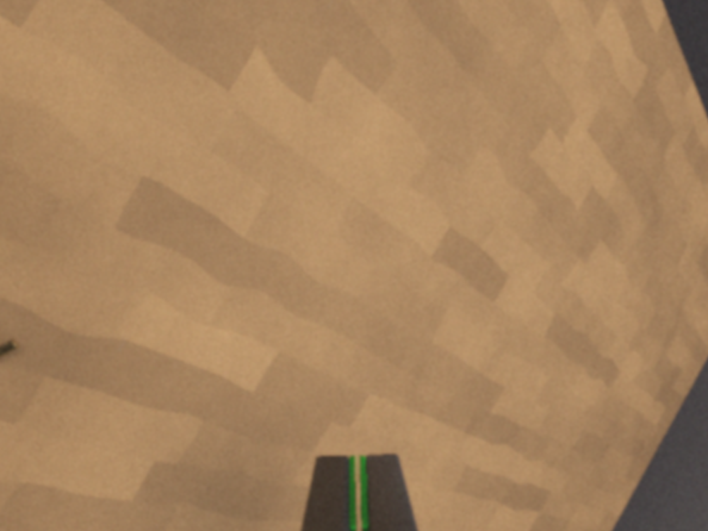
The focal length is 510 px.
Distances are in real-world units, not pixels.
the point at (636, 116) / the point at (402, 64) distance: 21.1 cm
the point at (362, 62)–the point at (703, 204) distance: 38.5 cm
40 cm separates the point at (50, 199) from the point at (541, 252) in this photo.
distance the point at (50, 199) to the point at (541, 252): 40 cm
